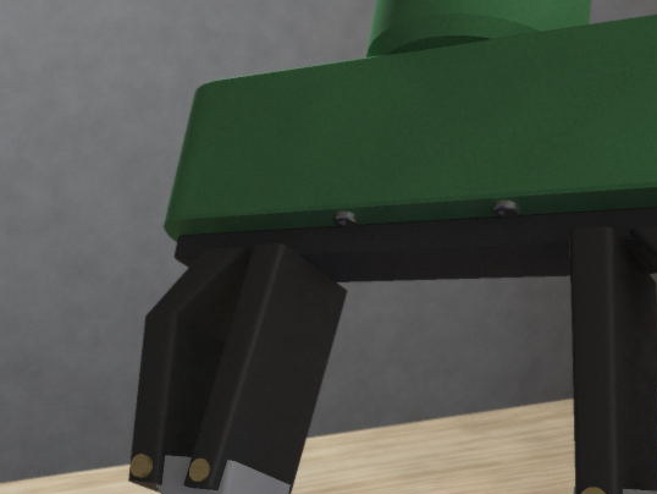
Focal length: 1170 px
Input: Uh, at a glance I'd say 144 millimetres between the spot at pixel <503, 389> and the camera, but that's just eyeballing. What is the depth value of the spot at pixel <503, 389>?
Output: 3122 millimetres
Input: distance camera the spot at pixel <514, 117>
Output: 216 millimetres
